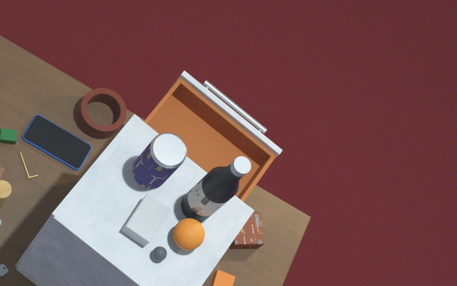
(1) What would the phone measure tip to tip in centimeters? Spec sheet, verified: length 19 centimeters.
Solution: 19
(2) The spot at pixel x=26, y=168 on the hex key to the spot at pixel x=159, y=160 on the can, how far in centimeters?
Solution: 71
